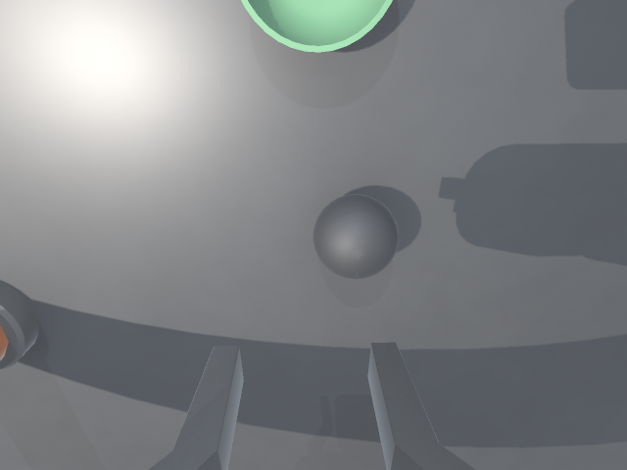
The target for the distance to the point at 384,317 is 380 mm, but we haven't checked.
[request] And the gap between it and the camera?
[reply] 307 mm.
